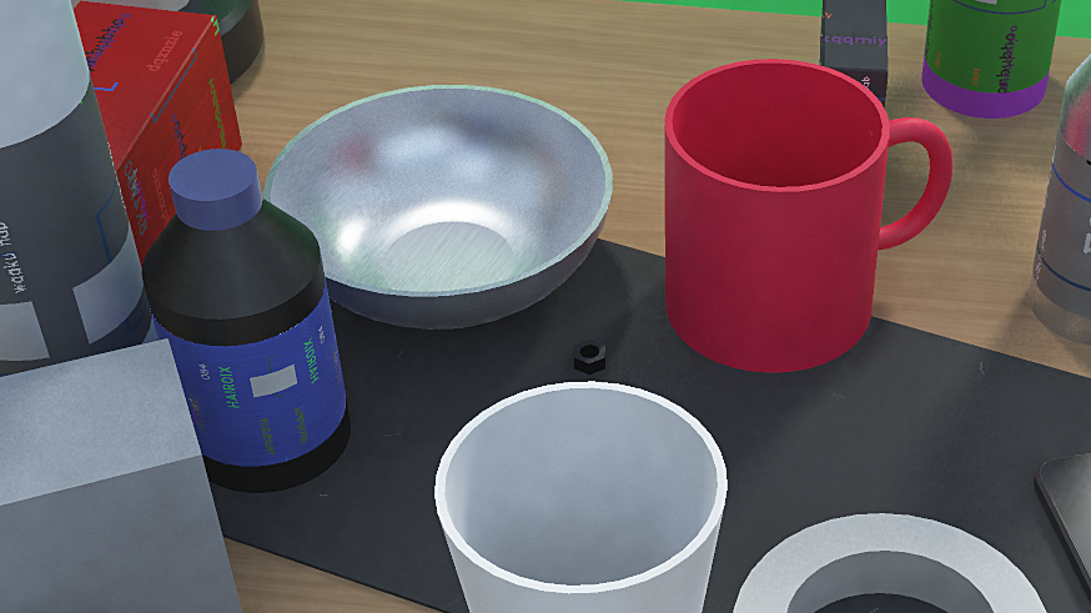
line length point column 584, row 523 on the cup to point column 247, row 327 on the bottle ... 14 centimeters.
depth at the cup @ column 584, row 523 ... 64 centimeters.
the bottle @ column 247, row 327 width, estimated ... 6 centimeters.
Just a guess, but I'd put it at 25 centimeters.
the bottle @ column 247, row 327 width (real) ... 6 centimeters.
